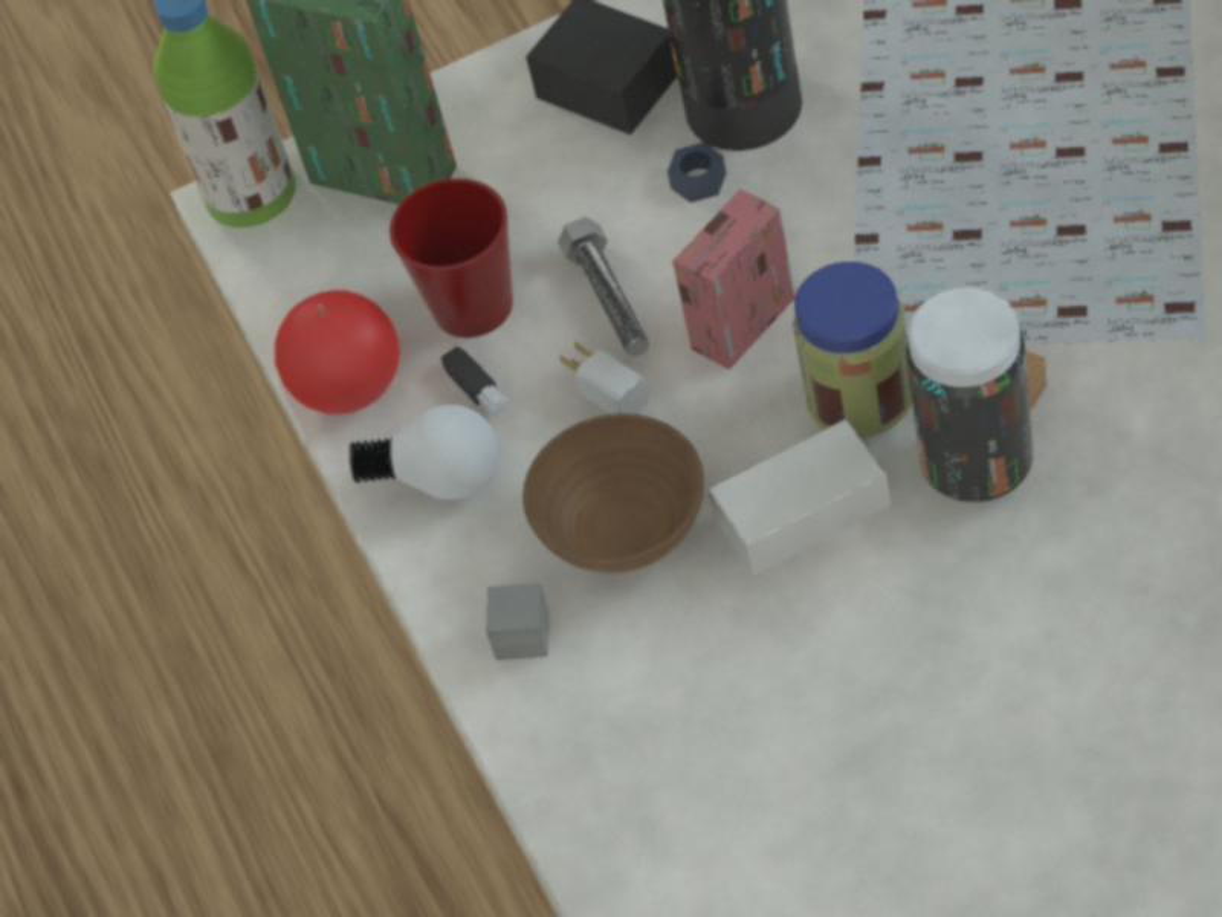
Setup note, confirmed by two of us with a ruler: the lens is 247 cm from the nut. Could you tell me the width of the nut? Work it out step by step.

Distance from the camera ≈ 247.0 cm, as given
Endpoints: (670, 179), (724, 165)
Size in the image = √((724 - 670)² + (179 - 165)²) = 56 px
Focal length ≈ 3150 px
True size = distance from the camera × size in the image / focal length = 247.0 × 56 / 3150 = 4.4 cm
